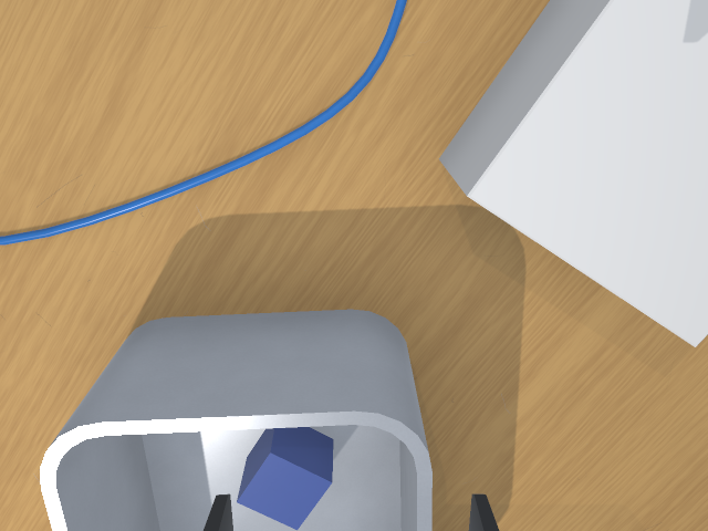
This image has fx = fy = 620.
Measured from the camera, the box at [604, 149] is 201mm away.
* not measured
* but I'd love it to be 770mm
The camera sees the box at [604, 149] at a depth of 201mm.
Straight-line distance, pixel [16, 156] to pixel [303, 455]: 185mm.
